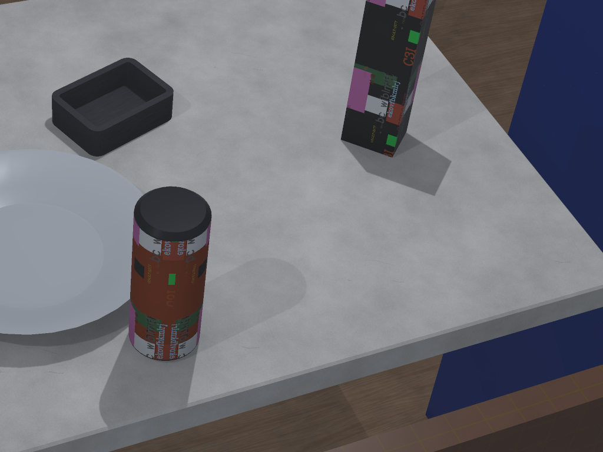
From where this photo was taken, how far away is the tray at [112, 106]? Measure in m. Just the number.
1.205
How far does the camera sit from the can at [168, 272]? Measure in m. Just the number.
0.941
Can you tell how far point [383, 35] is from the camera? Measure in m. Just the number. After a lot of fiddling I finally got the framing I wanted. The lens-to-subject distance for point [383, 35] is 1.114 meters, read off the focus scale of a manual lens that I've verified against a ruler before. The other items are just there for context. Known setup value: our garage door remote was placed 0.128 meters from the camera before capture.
1.114
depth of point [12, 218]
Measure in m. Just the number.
1.083
